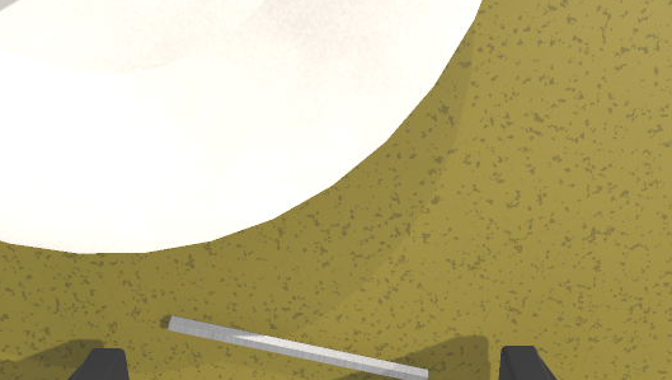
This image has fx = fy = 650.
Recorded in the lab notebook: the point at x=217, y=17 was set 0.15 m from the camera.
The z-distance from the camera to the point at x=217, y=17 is 0.15 m.
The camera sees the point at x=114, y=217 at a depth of 0.15 m.
